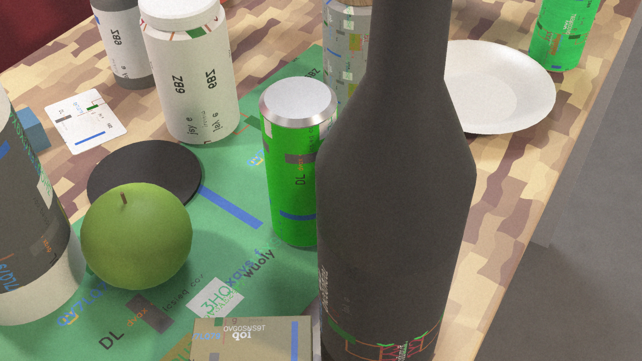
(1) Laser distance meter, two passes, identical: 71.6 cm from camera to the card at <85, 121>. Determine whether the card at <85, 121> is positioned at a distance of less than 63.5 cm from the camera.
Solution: nope
